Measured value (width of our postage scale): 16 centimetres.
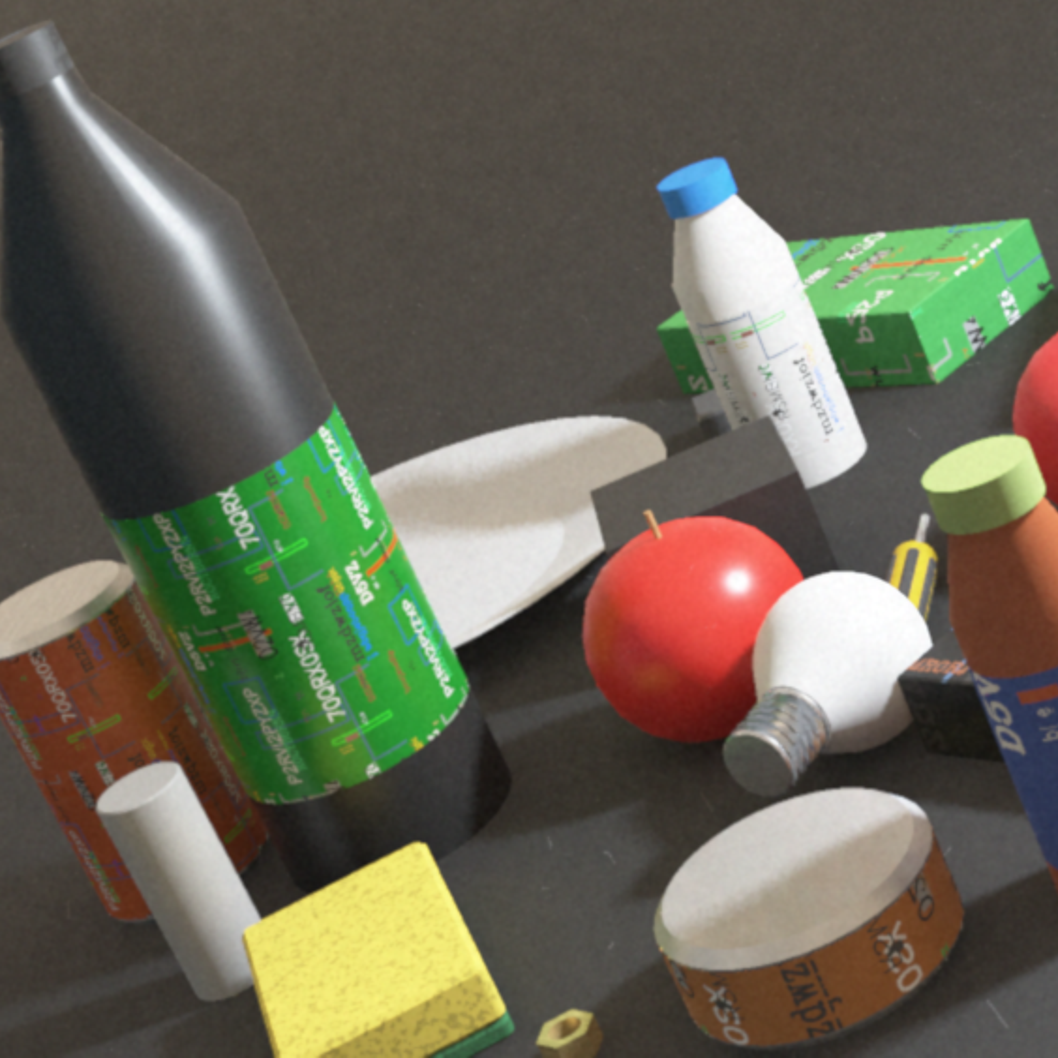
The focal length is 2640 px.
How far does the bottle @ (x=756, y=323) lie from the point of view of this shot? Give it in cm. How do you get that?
Actual size ≈ 4.9 cm
Edges: (697, 348), (807, 303)
Apparent size = √((807 - 697)² + (348 - 303)²) = 119 px
Distance from the camera = focal length · actual size / apparent size = 2640 · 4.9 / 119 = 108.7 cm
